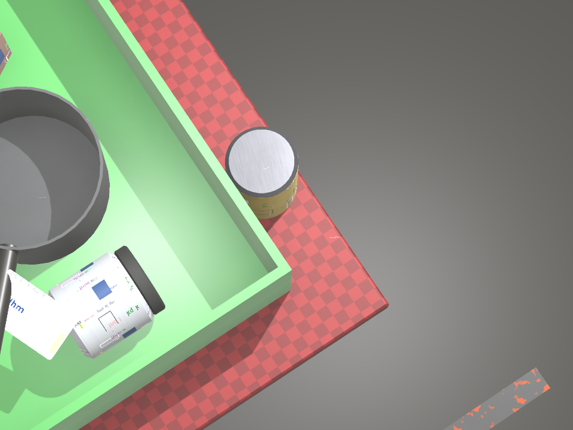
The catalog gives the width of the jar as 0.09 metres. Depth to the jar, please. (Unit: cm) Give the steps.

Actual span = 9.0 cm (your figure)
Opposite edges: (78, 319), (146, 275)
Span in pixels = sqrt((146 - 78)^2 + (319 - 275)^2) = 81 px
Focal length ≈ 1630 px
Depth = focal length * actual span / span in pixels = 1630 * 9.0 / 81 = 181.1 cm
